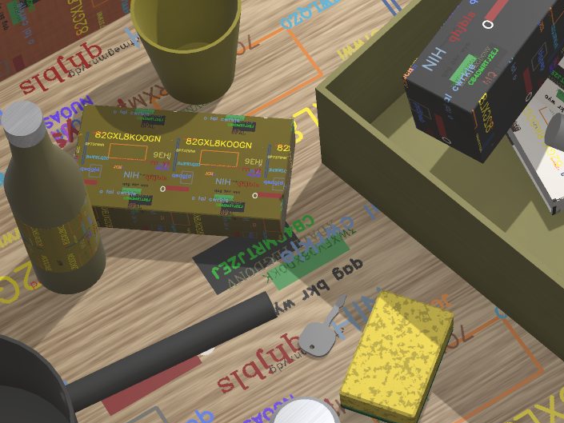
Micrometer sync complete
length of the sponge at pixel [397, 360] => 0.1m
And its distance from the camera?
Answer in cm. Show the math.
Physical size ≈ 10.0 cm (from the question)
Endpoints: (374, 417), (418, 301)
Size in pixels = √((418 - 374)² + (417 - 301)²) = 124 px
Focal length ≈ 2090 px
Distance = focal length · physical size / size in pixels = 2090 · 10.0 / 124 = 168.5 cm
